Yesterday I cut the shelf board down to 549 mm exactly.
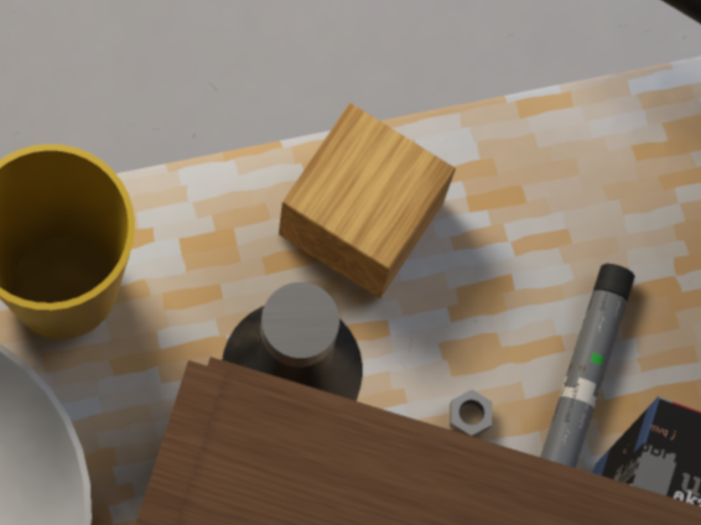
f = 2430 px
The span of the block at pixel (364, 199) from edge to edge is 62 mm.
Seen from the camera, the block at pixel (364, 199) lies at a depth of 1129 mm.
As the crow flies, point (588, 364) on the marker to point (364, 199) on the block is 135 mm.
